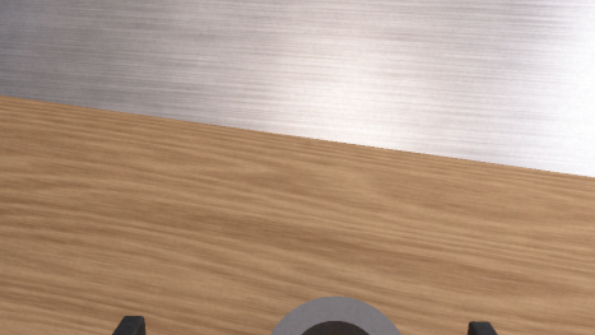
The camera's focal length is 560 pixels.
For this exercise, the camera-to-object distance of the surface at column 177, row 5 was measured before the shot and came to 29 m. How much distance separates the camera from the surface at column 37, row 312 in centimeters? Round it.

Roughly 21 cm from the viewpoint.

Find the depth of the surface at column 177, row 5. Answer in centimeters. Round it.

Roughly 29 cm. The 29 m figure must have the wrong number or unit.

